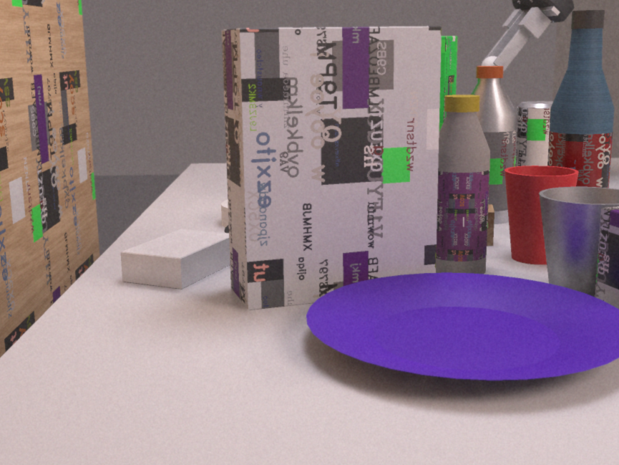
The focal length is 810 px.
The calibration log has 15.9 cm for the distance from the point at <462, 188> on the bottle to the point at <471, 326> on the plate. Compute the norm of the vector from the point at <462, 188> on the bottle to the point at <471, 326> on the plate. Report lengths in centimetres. 15.9 centimeters
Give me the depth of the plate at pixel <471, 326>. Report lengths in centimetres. about 58.9 centimeters
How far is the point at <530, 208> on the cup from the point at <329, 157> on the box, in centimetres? about 22.2 centimeters
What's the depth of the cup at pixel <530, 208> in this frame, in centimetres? about 75 centimeters
